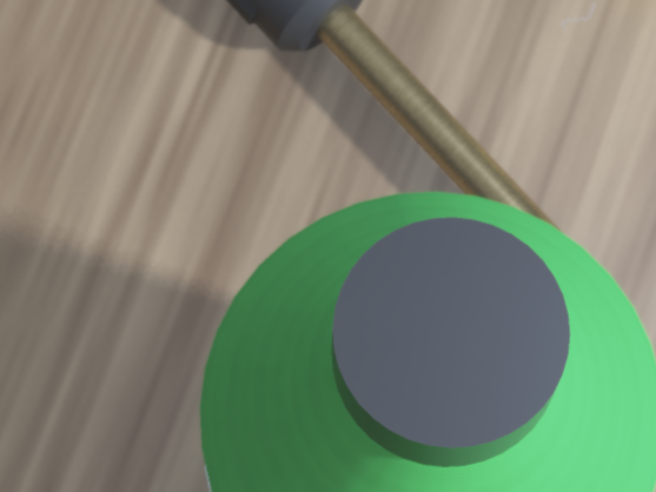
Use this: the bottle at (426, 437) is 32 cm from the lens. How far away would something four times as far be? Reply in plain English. Going by the figure you gave, it's 128 cm.
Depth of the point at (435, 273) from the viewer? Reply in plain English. The distance from the camera to the point at (435, 273) is 32.6 cm.
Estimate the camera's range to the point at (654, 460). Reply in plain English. The point at (654, 460) is at a depth of 36.9 cm.
